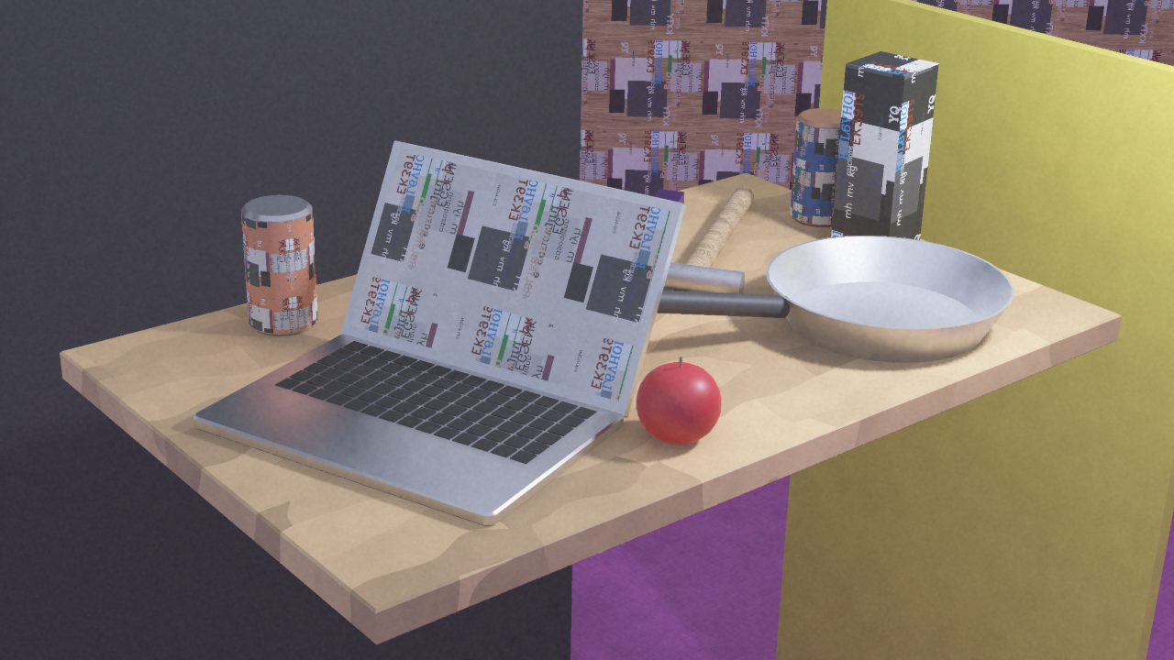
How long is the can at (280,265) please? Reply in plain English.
13 centimetres.
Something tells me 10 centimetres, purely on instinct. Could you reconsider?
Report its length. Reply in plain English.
I'd say 13 centimetres.
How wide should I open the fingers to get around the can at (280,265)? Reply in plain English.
Roughly 6 centimetres.
